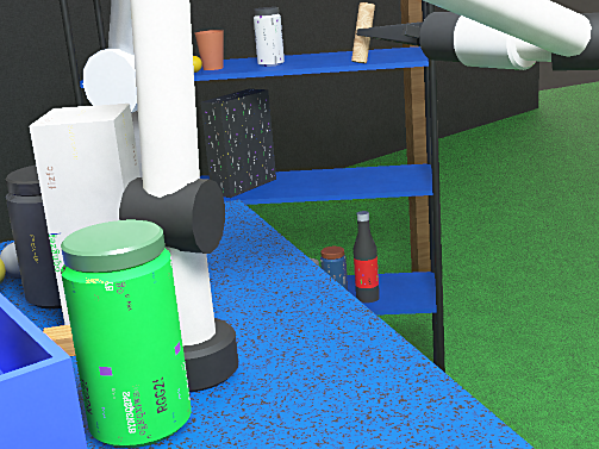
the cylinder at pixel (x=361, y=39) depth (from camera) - 1.122 m
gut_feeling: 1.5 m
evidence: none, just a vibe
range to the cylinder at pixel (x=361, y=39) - 1.122 m
